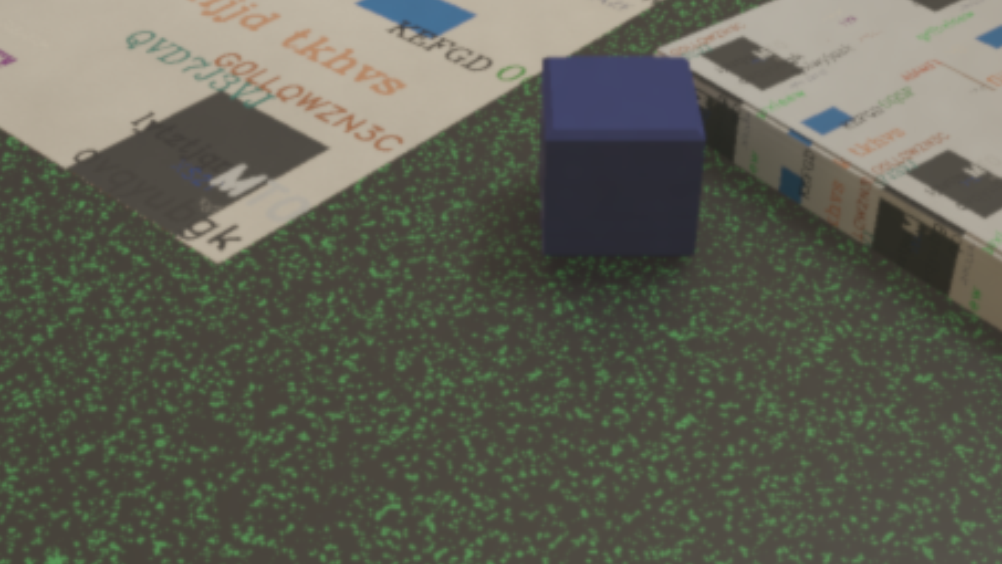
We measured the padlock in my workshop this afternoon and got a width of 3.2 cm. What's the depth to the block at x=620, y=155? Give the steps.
True size ≈ 2.9 cm
Opposite edges: (540, 155), (702, 155)
Size in the image = 702 - 540 = 162 px
Focal length ≈ 1540 px
Distance = focal length * true size / size in the image = 1540 * 2.9 / 162 = 27.6 cm
